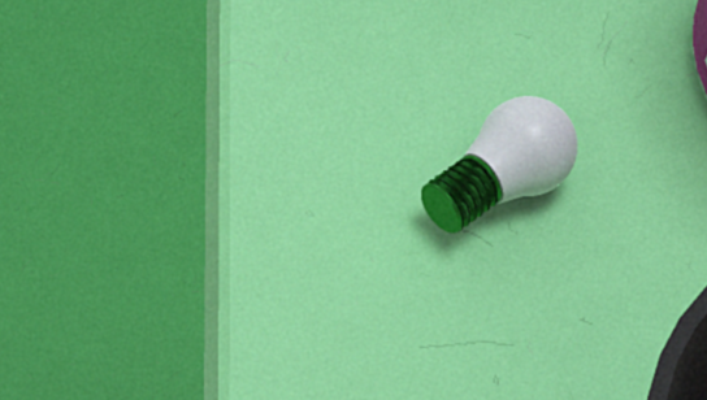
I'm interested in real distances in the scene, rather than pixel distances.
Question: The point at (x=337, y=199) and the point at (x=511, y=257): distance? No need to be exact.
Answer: 4 centimeters

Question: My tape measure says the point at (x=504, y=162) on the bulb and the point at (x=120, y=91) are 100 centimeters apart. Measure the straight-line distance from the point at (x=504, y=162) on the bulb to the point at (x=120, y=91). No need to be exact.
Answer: 100 centimeters

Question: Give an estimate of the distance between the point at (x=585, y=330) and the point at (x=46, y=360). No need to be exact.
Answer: 92 centimeters

